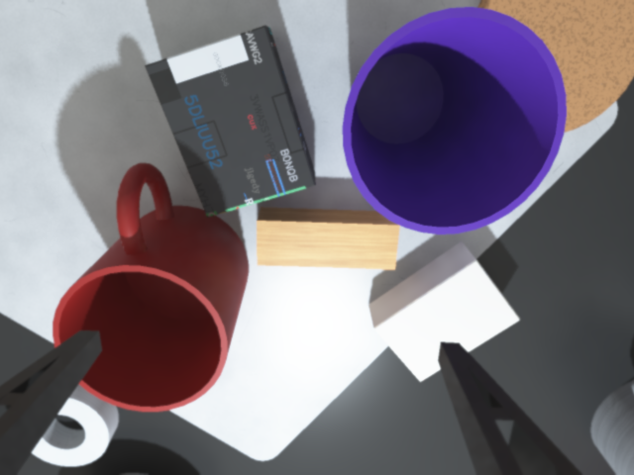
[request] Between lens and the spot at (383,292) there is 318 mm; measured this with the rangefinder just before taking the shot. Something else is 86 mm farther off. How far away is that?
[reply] 404 mm.
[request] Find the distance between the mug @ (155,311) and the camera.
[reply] 316 mm.
